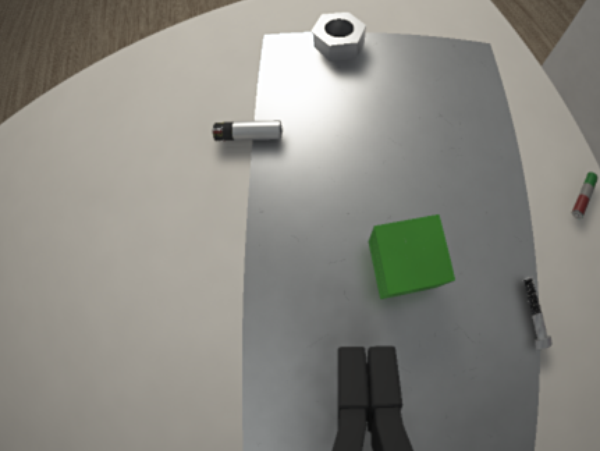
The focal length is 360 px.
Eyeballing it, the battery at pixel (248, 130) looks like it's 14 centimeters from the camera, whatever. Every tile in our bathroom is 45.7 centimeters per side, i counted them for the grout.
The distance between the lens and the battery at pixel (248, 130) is 25 centimeters.
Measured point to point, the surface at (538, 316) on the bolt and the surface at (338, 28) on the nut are 27.4 centimeters apart.
